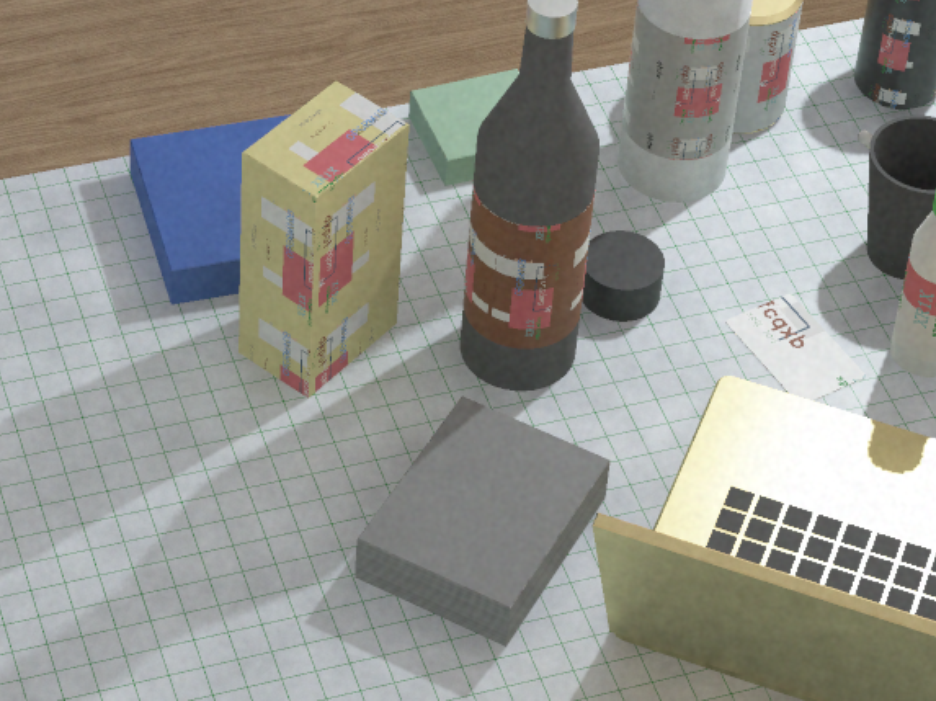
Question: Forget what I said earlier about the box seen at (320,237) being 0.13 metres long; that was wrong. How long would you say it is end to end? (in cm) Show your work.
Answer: Depth ≈ 207.8 cm
Endpoints: (309, 396), (329, 88)
Span in pixels = √((329 - 309)² + (396 - 88)²) = 309 px
Focal length ≈ 3290 px
True span = depth · span in pixels / focal length = 207.8 · 309 / 3290 = 19.5 cm
